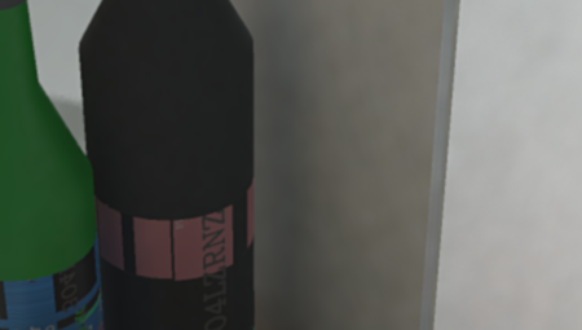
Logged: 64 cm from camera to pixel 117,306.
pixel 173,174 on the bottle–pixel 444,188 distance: 12 cm.
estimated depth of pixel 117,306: 64 cm.
